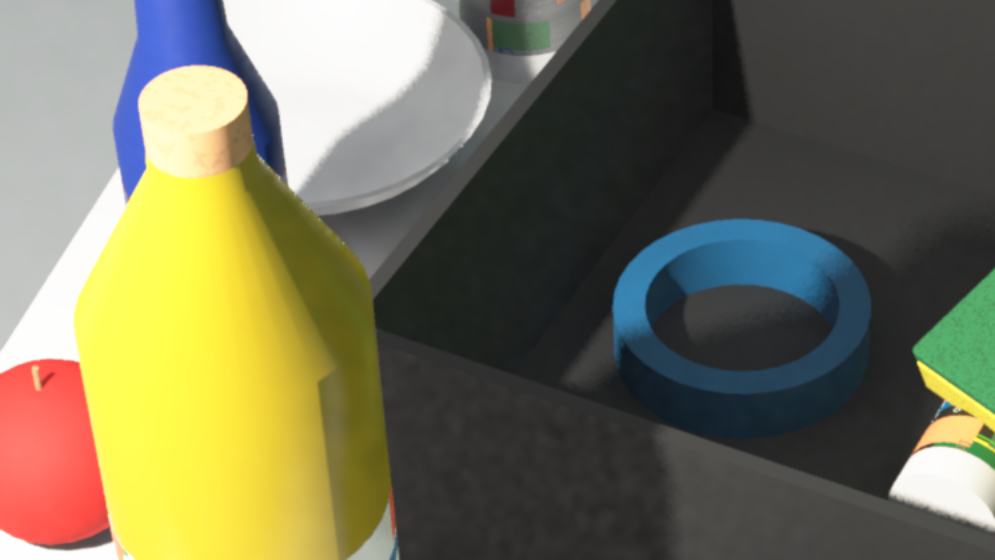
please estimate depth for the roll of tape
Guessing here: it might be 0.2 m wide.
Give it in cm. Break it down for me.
Physical size ≈ 9.8 cm
Opposite edges: (614, 328), (868, 328)
Apparent size = 868 - 614 = 254 px
Focal length ≈ 3210 px
Depth = focal length * physical size / apparent size = 3210 * 9.8 / 254 = 123.9 cm
